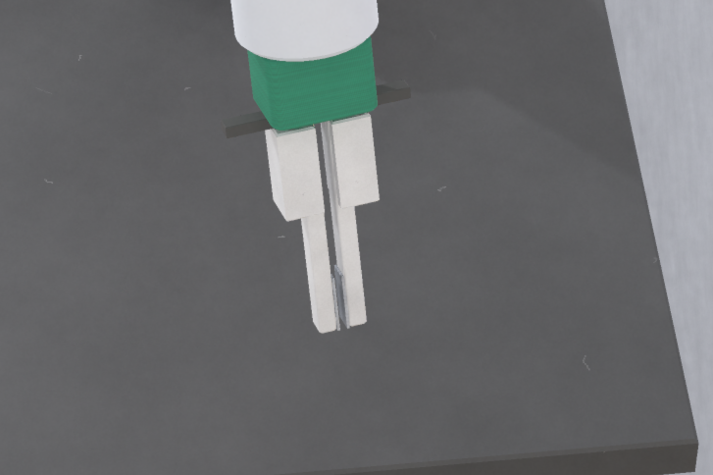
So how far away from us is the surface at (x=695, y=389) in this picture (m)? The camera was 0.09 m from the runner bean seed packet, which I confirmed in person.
Roughly 2.94 m.
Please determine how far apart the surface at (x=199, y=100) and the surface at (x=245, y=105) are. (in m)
Roughly 0.03 m.
